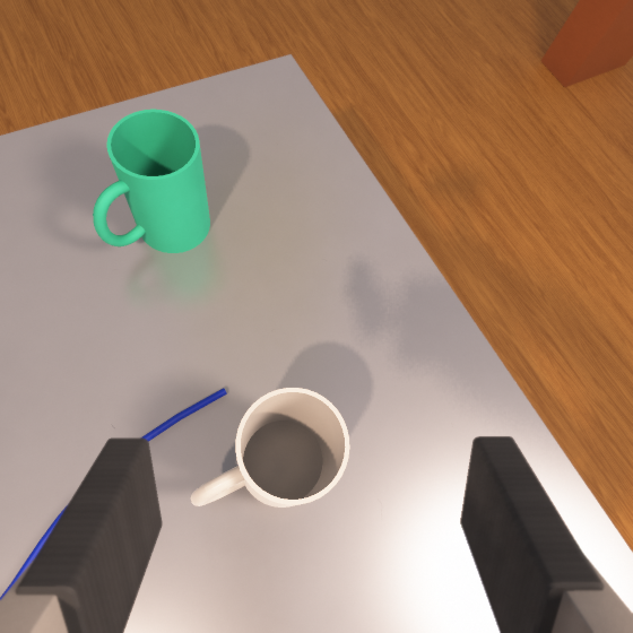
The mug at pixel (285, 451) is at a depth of 39.7 cm.
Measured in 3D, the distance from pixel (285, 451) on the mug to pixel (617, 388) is 111.5 cm.
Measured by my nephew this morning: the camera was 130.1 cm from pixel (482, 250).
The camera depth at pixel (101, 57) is 139.1 cm.
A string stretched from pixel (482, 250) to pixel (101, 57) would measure 122.4 cm.
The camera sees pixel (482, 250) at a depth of 130.1 cm.
